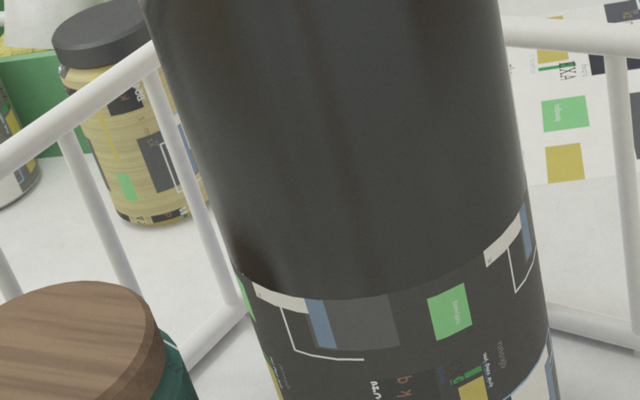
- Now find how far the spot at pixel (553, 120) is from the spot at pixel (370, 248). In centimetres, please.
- 37.9 cm or so.
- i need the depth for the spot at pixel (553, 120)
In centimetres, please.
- The depth is 61.1 cm.
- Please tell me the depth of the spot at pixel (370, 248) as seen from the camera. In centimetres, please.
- 25.7 cm from the camera.
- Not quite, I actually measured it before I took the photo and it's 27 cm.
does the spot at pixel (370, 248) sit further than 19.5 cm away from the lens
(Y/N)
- Y.
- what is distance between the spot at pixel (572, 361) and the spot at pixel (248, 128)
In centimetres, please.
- Straight line: 26.5 cm.
